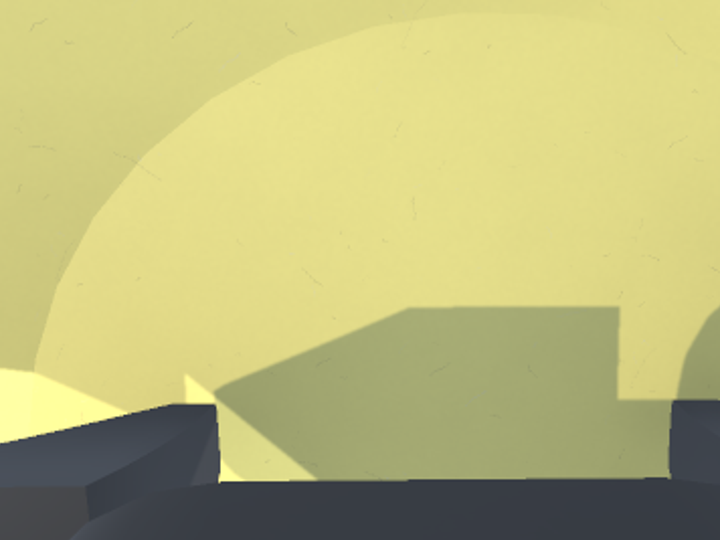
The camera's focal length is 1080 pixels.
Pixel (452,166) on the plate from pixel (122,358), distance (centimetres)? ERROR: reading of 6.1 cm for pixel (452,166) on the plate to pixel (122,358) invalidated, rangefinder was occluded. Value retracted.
5.1
